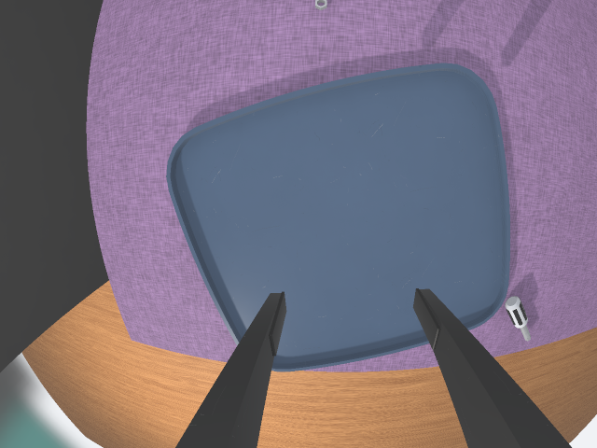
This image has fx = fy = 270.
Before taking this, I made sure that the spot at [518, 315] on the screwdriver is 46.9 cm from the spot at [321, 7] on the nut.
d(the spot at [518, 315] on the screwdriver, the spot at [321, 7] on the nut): 46.9 cm
